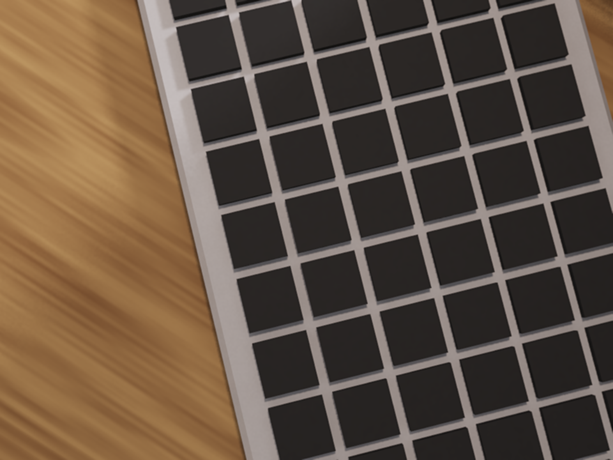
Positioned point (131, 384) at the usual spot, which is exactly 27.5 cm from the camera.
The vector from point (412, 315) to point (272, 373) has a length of 4.8 cm.
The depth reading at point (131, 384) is 27.5 cm.
